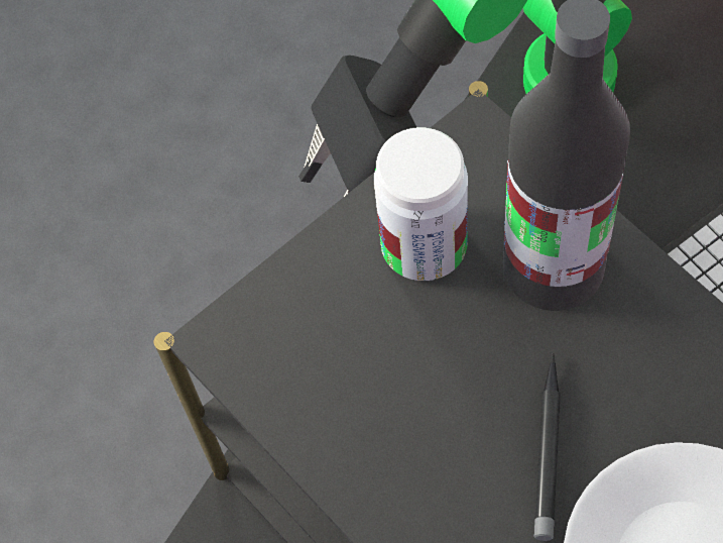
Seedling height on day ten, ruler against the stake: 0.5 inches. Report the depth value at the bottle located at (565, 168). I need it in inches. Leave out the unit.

35.8

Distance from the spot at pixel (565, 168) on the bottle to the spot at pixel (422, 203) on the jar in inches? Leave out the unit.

4.8

